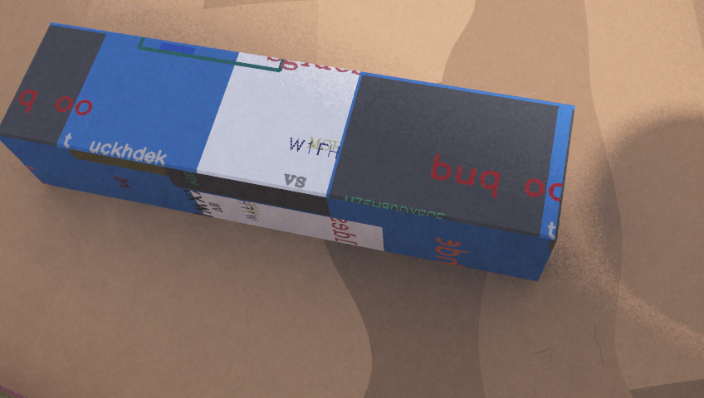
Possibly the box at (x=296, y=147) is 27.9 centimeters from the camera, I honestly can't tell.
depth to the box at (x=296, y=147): 23.4 centimeters.
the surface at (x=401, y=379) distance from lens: 23.8 centimeters.
